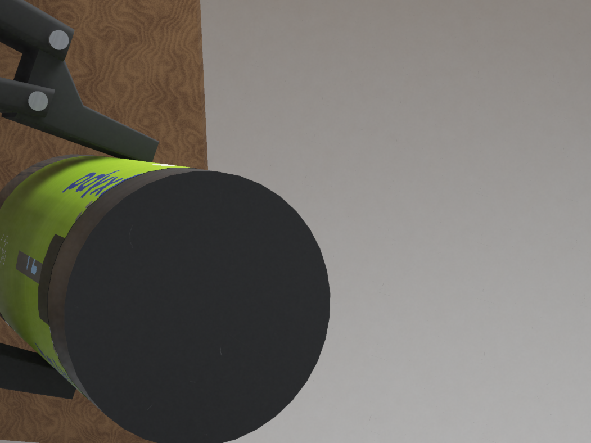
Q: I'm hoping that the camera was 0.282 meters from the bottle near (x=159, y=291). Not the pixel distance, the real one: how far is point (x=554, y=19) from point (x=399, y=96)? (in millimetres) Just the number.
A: 560
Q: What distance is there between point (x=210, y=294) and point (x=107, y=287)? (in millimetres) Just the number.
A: 20
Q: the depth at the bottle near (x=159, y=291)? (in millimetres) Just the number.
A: 231
